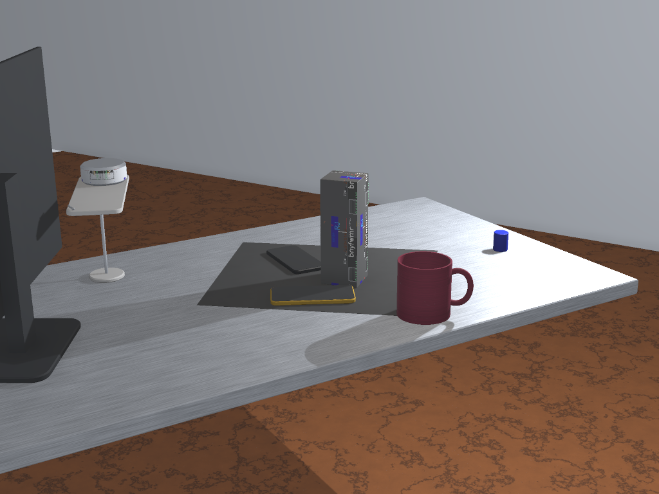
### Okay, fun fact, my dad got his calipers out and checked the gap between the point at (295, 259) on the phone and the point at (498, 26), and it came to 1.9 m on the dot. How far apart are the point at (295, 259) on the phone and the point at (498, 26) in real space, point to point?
1.9 m

